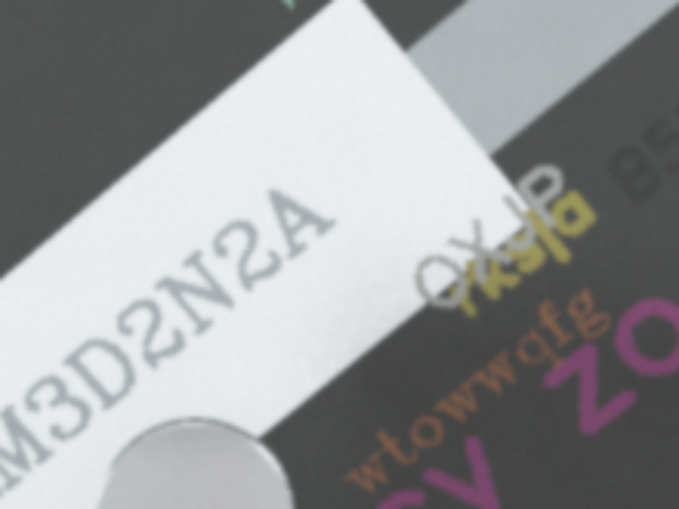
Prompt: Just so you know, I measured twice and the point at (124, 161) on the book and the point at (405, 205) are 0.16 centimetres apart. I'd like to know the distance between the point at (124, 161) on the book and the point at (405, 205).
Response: That 0.16 centimetres doesn't fit this picture. I'd estimate 2.5 centimetres.

